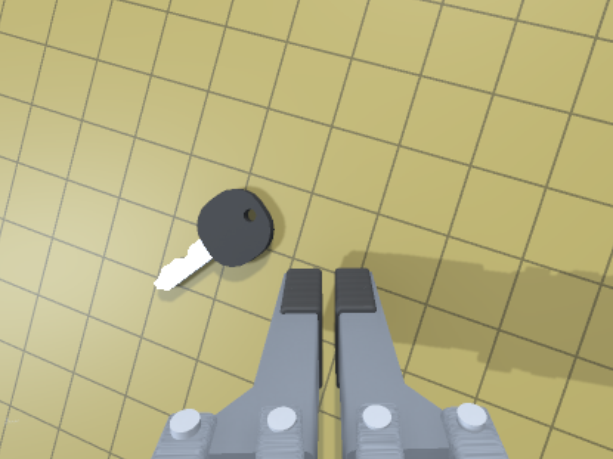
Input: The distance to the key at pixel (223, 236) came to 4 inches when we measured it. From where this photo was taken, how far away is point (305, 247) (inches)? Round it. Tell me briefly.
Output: The distance between the lens and point (305, 247) is 4 inches.
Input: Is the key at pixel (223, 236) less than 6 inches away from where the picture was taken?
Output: Yes.
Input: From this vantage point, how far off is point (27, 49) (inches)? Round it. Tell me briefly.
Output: Seen from the camera, point (27, 49) lies at a depth of 4 inches.
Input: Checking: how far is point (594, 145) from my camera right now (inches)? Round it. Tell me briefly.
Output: In camera coordinates, point (594, 145) has a depth of 3 inches.
